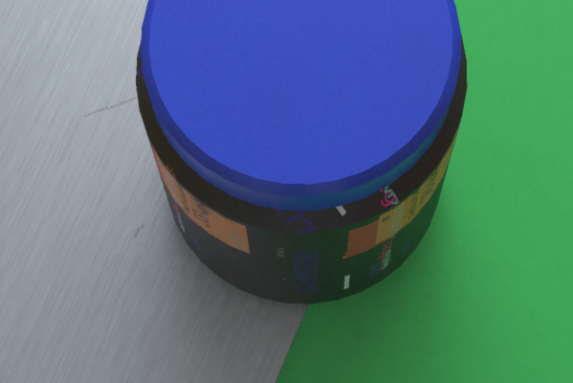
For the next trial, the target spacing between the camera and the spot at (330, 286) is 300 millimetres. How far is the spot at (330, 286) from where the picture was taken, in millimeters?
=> It's about 397 millimetres away.
